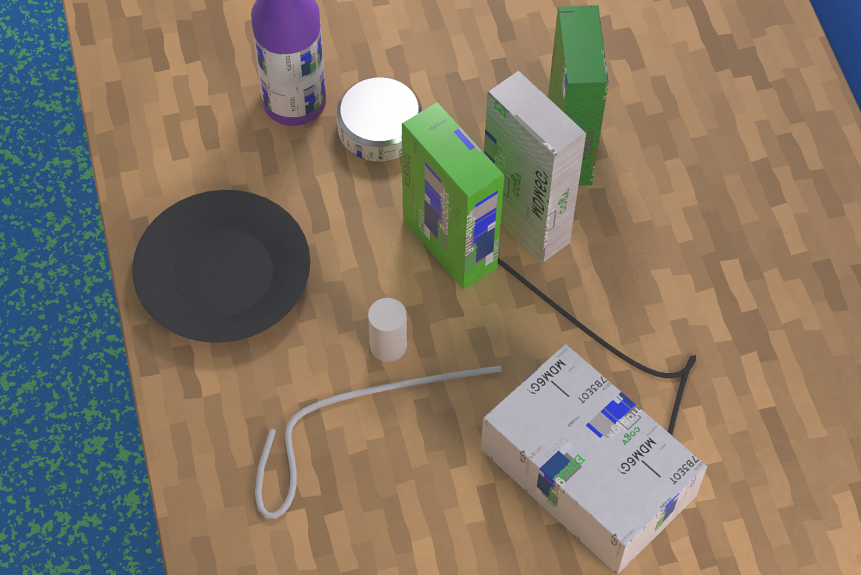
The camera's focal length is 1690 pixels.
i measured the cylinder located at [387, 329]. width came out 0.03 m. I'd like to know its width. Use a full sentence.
The true width of the cylinder located at [387, 329] is 0.03 m.
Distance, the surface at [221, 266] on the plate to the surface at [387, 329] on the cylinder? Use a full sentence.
Measured point to point, the surface at [221, 266] on the plate and the surface at [387, 329] on the cylinder are 0.18 m apart.
